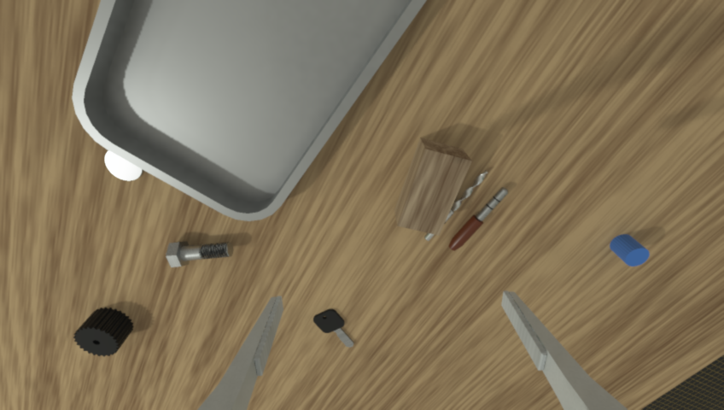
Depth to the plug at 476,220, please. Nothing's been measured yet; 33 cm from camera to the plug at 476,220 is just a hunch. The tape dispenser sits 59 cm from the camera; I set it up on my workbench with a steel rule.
It's 26.1 cm away.
